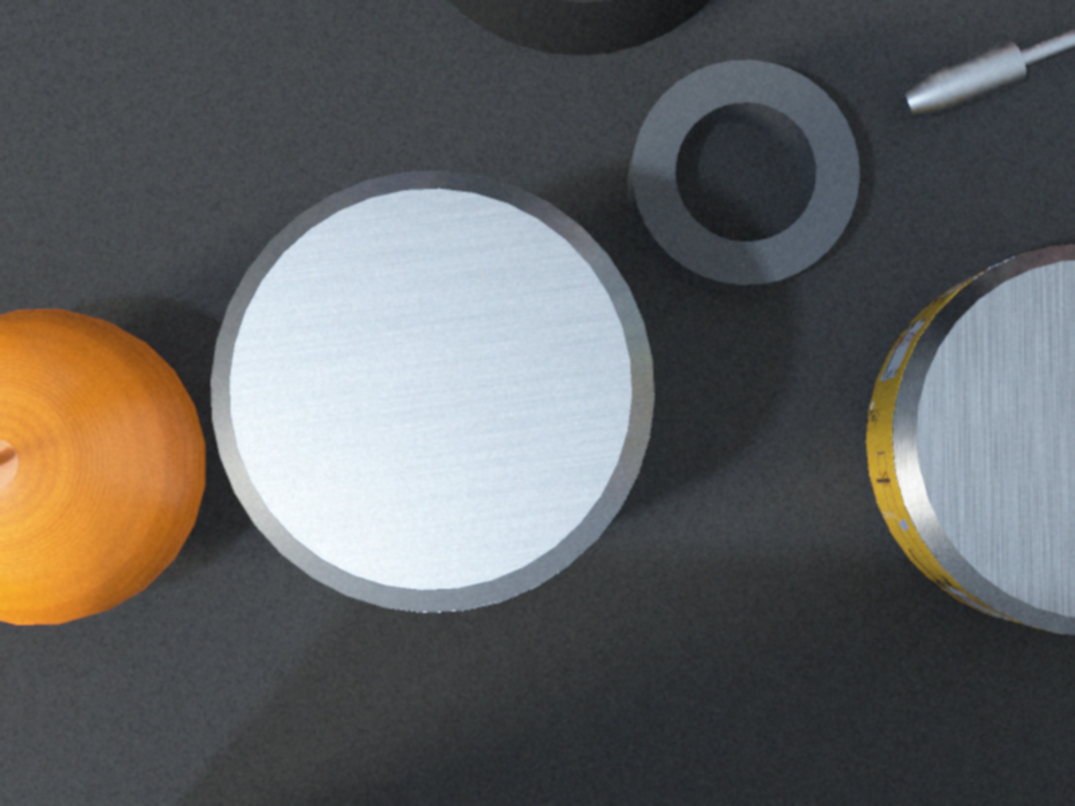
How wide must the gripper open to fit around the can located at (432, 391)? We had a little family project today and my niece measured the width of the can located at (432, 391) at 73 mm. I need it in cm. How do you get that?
Physical size = 7.3 cm (your figure)
Answer: 7.3 cm
